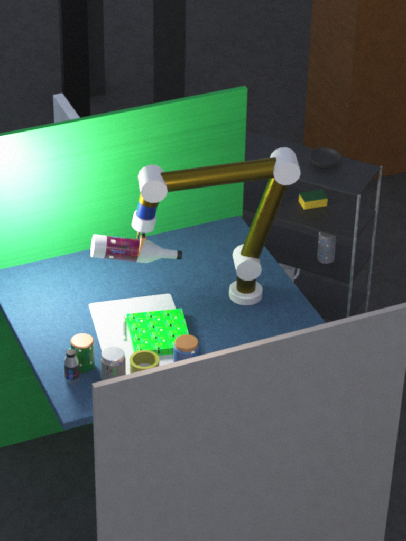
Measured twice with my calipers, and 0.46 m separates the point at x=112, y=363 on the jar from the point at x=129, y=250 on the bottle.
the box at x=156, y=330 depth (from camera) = 4.86 m
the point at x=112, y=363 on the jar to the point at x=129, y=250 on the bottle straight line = 0.46 m
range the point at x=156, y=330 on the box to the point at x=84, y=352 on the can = 0.3 m
